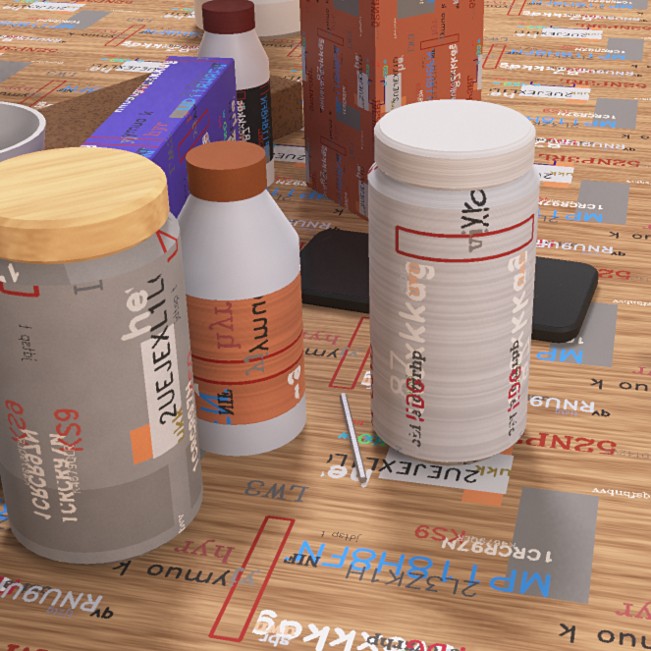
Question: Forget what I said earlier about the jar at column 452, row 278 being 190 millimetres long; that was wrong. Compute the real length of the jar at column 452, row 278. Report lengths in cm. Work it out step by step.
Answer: Distance ≈ 47.3 cm
Edge pixels: (454, 99), (454, 464)
Span in the image = 464 − 99 = 365 px
Focal length ≈ 1220 px
True span = distance × span in the image / focal length = 47.3 × 365 / 1220 = 14.2 cm
